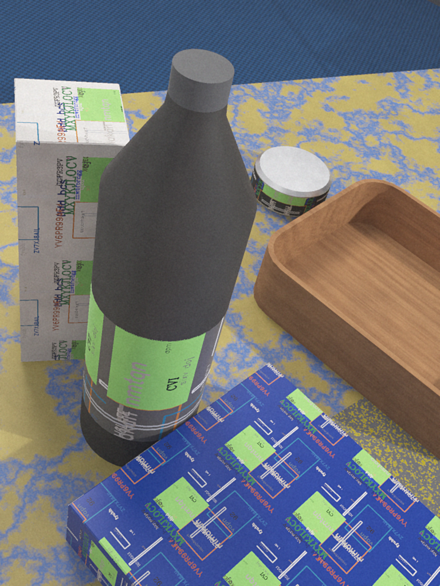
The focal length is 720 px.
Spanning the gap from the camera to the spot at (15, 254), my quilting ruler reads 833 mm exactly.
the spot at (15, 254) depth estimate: 833 mm
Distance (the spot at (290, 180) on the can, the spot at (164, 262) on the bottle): 509 mm
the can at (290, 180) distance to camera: 953 mm
